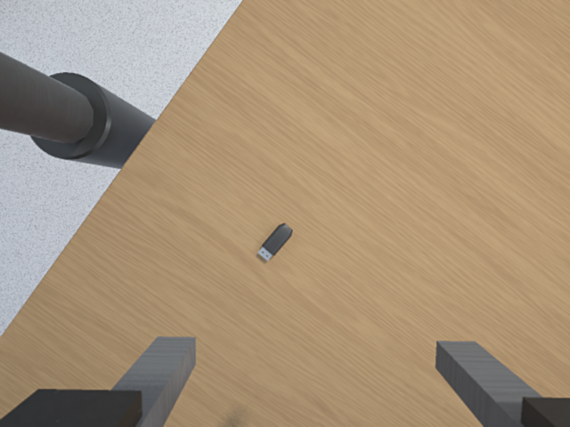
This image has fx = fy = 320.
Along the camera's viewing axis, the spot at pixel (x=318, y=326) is 361 millimetres out.
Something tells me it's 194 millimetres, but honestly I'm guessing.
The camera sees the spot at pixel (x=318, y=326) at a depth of 361 millimetres.
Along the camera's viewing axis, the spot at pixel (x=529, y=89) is 349 millimetres out.
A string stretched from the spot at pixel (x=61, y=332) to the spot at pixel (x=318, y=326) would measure 291 millimetres.
